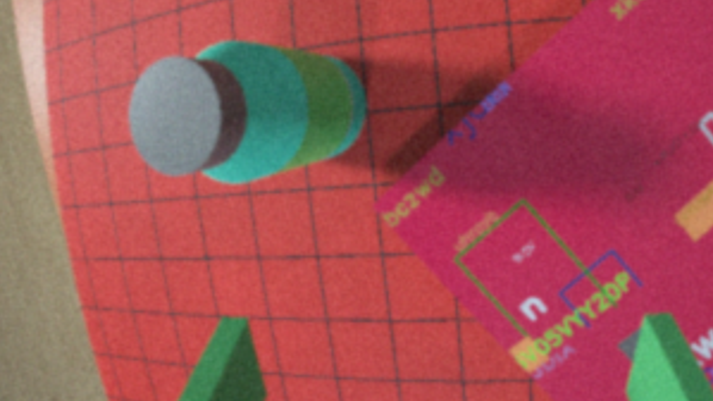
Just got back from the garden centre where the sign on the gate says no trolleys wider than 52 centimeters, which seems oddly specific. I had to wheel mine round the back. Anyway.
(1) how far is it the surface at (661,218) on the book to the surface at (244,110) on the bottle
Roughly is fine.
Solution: About 14 centimeters
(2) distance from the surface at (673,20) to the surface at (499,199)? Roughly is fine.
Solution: About 9 centimeters
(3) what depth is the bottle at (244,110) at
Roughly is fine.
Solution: About 14 centimeters
